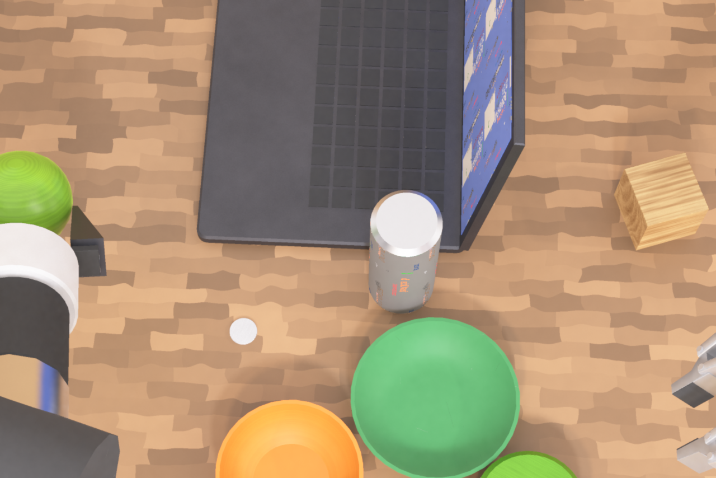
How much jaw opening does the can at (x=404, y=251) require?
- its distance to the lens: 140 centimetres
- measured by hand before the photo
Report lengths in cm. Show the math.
Depth = 140.0 cm (as stated)
Endpoints: (369, 250), (438, 253)
Size in pixels = √((438 - 369)² + (253 - 250)²) = 69 px
Focal length ≈ 1470 px
Real size = depth × size in pixels / focal length = 140.0 × 69 / 1470 = 6.6 cm
